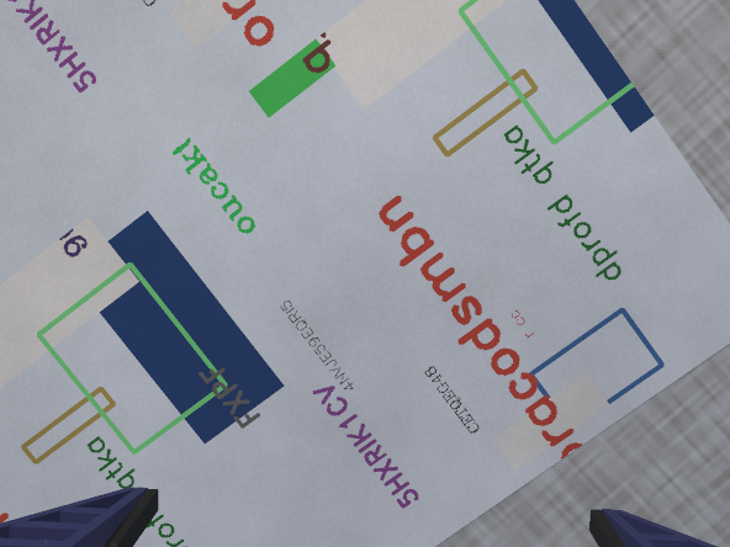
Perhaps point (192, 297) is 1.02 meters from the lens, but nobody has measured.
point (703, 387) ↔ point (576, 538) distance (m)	0.05
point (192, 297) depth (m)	0.18
